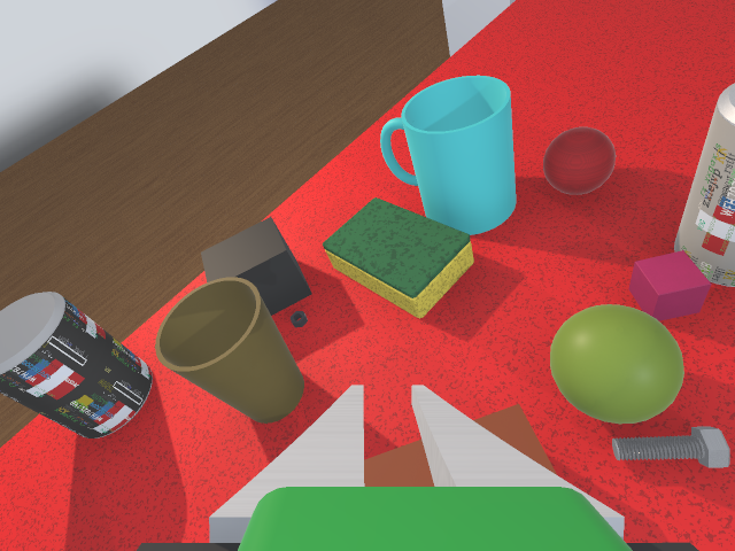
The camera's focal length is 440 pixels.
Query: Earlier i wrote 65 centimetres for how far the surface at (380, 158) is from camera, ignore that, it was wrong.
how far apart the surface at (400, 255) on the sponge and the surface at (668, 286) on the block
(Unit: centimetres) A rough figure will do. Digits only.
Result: 18
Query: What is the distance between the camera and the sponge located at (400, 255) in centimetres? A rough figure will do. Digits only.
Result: 36
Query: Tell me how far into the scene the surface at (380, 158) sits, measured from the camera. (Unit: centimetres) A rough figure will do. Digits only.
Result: 52
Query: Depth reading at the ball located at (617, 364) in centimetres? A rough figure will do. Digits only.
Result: 22
